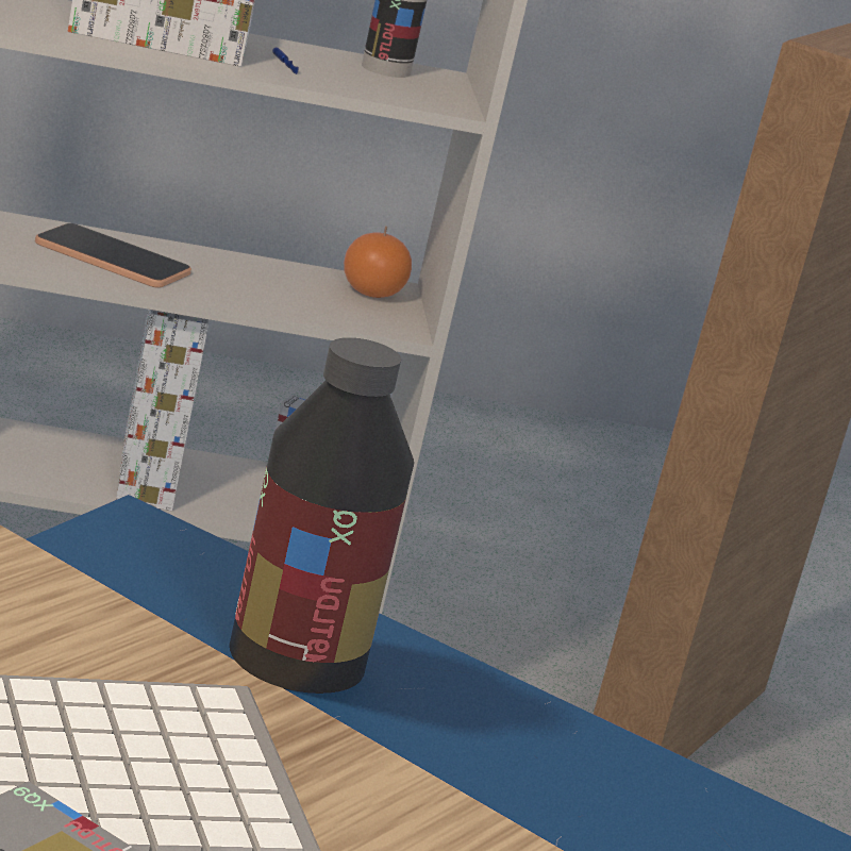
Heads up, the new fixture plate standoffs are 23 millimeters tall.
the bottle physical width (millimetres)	59
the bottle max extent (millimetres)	150
